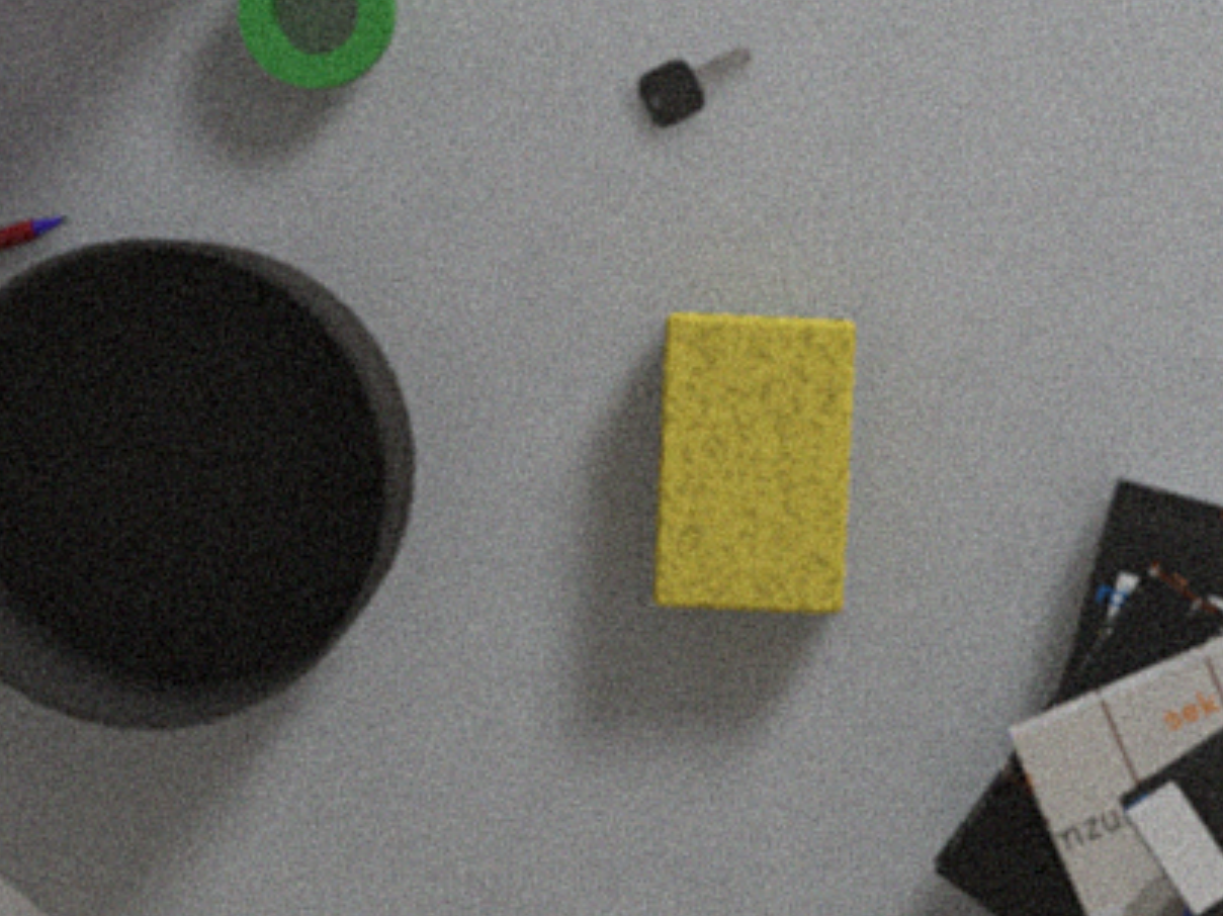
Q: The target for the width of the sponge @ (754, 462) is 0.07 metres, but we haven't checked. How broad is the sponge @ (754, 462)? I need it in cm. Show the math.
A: Distance ~ 154.5 cm
Edges: (658, 458), (849, 467)
Size in the image = sqrt((849 - 658)**2 + (467 - 458)**2) = 191 px
Focal length ~ 4310 px
True size = distance * size in the image / focal length = 154.5 * 191 / 4310 = 6.8 cm
